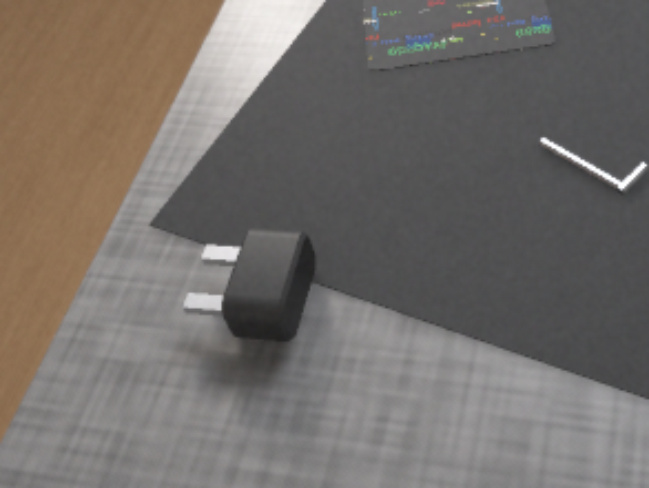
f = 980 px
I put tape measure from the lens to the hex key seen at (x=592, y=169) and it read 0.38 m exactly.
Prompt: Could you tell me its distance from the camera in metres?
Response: 0.38 m

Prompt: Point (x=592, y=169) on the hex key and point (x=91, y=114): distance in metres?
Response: ~1.509 m

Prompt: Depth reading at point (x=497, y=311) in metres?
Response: ~0.353 m

